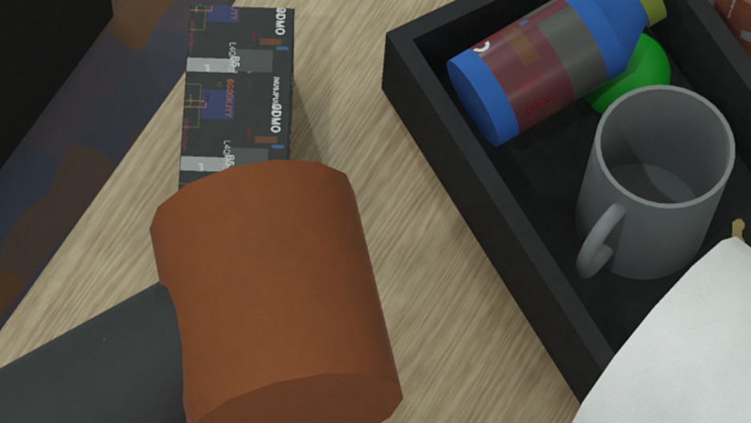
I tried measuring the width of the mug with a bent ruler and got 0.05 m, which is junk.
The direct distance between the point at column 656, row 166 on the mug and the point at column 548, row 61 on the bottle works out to 0.14 m.
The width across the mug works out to 0.08 m.
